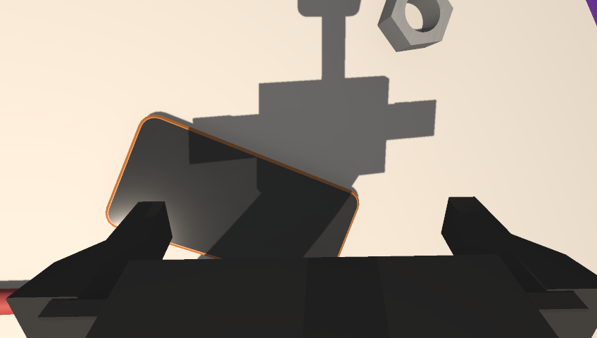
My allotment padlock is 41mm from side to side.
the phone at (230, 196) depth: 229mm
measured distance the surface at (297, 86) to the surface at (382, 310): 194mm
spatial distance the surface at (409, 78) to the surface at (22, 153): 247mm
